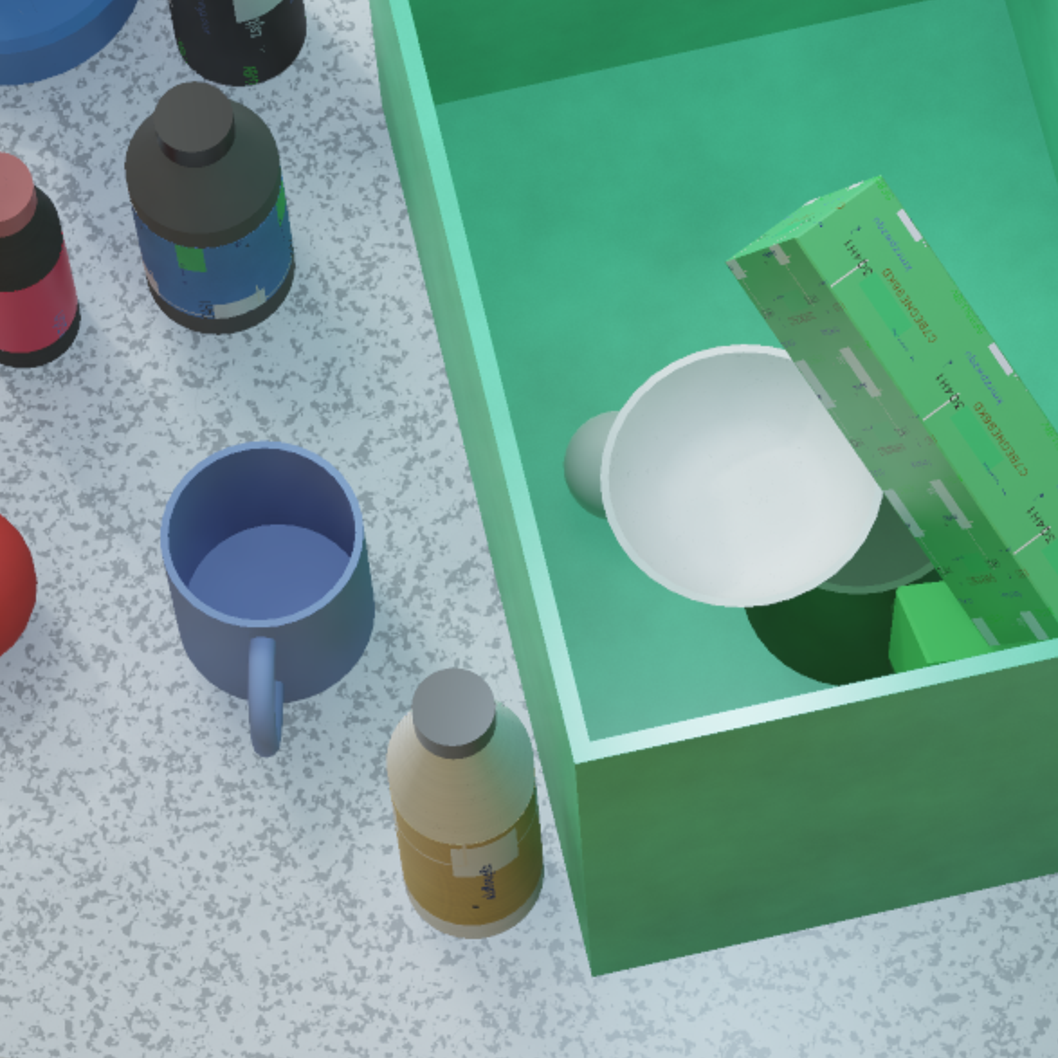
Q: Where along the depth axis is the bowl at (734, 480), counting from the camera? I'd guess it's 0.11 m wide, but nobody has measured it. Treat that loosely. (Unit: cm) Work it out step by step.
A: Real size ≈ 9.5 cm
Edge pixels: (627, 554), (829, 416)
Apparent size = √((829 - 627)² + (554 - 416)²) = 245 px
Focal length ≈ 6520 px
Distance from the camera = focal length × real size / apparent size = 6520 × 9.5 / 245 = 252.8 cm
